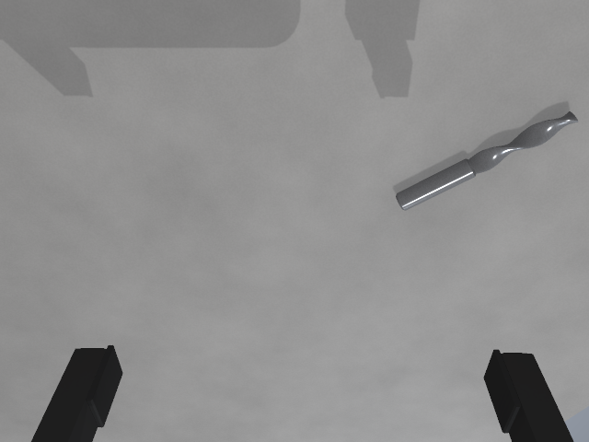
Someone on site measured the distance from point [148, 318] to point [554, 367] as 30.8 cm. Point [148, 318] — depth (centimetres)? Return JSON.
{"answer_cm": 35}

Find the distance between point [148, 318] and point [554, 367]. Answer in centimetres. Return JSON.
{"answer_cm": 30.8}

